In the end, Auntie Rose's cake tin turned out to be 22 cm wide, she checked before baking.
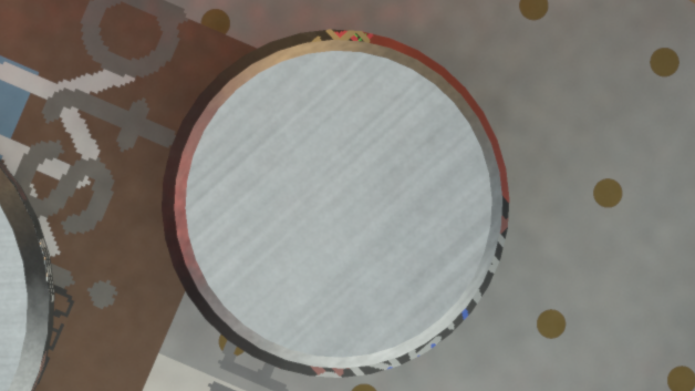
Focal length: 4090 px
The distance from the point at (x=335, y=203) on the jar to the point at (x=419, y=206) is 1.5 cm.
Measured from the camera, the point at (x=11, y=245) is 78.8 cm away.
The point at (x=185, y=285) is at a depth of 74.1 cm.
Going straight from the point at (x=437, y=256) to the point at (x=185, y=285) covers 4.9 cm.
